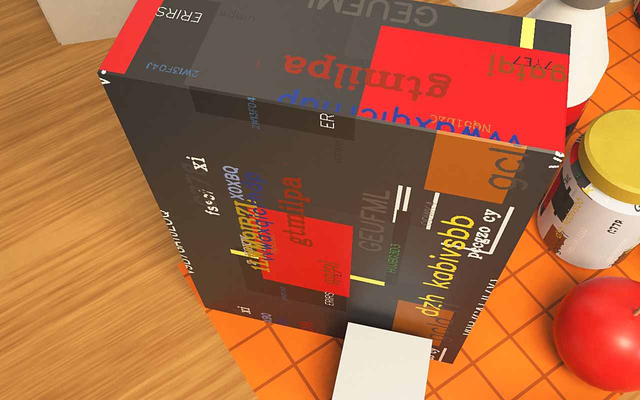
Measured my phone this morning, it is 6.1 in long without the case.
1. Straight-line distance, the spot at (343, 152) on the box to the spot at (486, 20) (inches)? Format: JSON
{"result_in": 2.9}
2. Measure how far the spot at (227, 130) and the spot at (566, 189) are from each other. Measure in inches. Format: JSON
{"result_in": 9.5}
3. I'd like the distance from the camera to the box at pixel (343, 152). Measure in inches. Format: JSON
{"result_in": 9.2}
